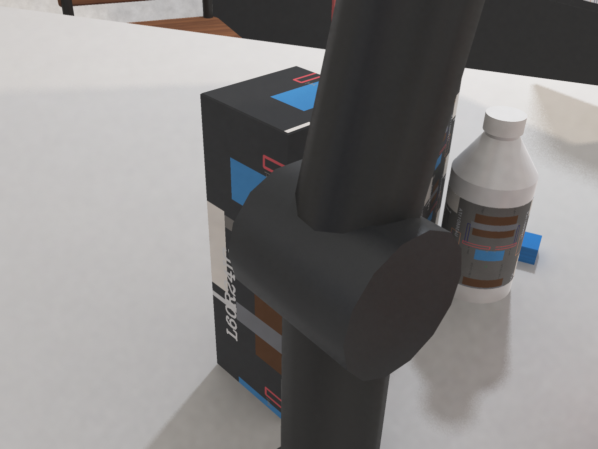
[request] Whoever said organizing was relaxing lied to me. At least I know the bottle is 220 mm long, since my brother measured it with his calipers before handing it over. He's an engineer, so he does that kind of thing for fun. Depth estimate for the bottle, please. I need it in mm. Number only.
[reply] 657
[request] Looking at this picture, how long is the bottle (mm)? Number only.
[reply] 220
